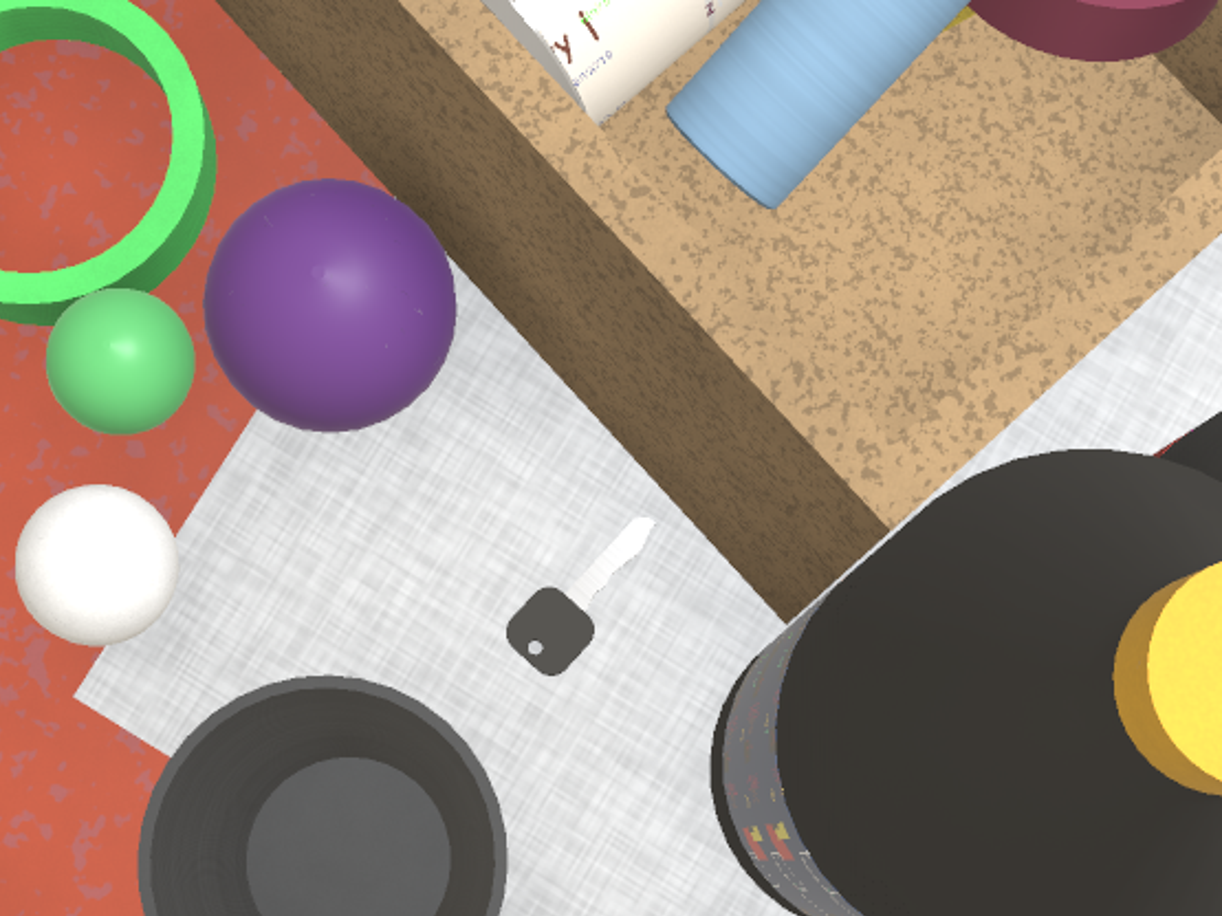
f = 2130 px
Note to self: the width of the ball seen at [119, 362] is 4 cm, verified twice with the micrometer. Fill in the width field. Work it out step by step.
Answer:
Real span = 4.0 cm (as stated)
So the width is 4.0 cm.
